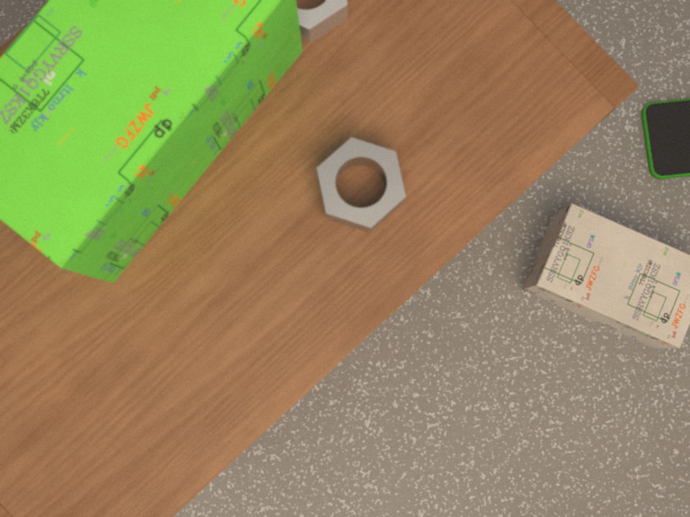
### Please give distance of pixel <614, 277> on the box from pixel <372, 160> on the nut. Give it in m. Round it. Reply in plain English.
approx 0.44 meters

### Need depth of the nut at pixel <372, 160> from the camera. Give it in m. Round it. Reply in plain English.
The depth is 0.37 meters.

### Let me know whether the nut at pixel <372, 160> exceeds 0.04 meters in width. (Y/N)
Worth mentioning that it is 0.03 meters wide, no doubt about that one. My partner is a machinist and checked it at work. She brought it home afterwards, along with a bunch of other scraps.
N

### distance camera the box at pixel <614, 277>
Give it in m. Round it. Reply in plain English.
Depth: 0.7 meters.

